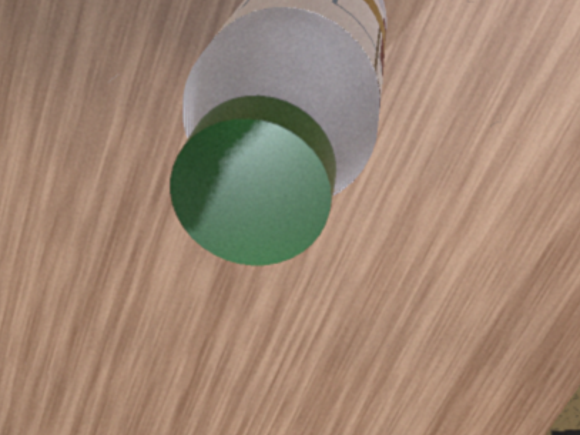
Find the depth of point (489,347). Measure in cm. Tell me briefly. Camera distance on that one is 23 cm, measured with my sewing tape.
23 cm.

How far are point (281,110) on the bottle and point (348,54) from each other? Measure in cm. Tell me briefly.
2.4 cm

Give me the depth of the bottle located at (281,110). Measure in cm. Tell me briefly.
The camera is 11 cm from the bottle located at (281,110).

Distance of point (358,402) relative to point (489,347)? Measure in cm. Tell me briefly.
I get 4.4 cm.

